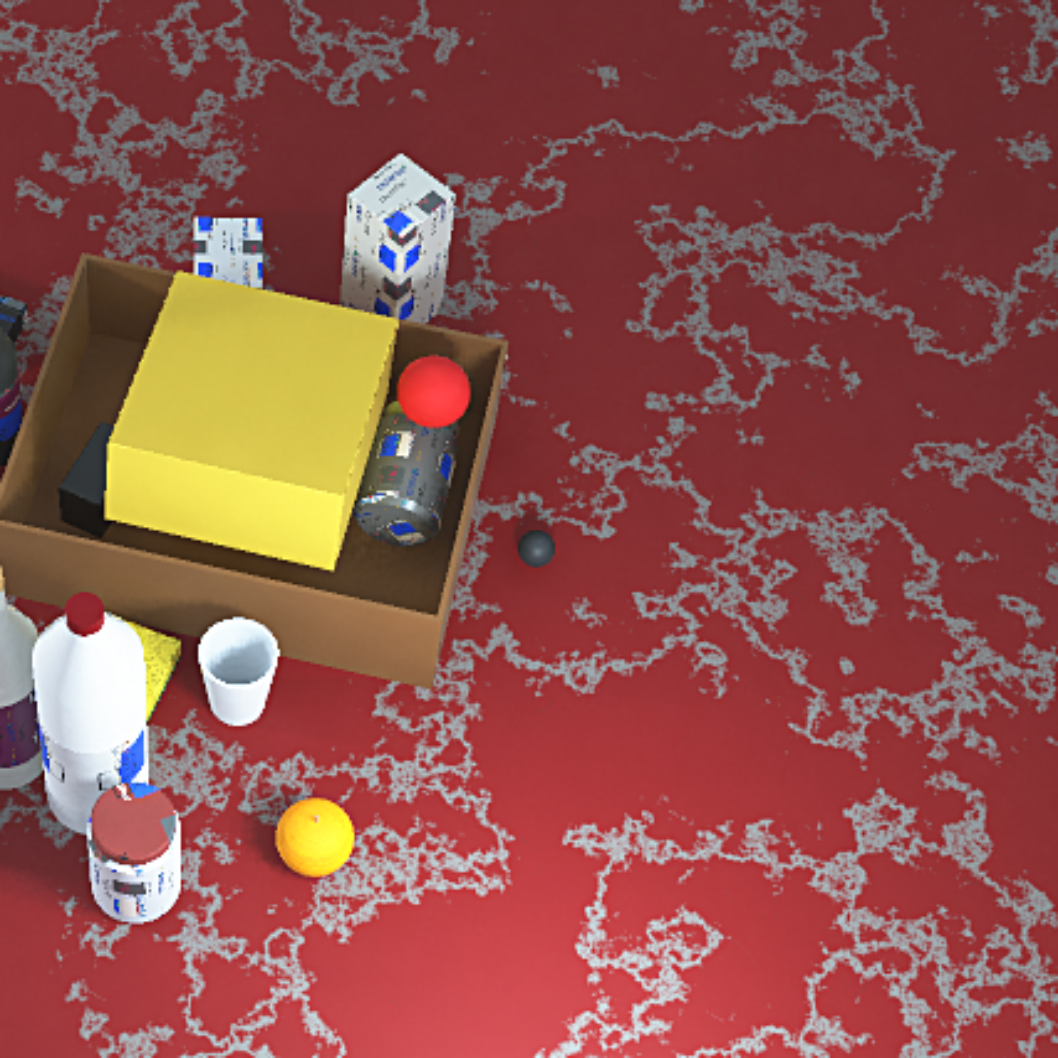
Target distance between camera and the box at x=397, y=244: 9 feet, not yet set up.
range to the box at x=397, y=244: 8 feet
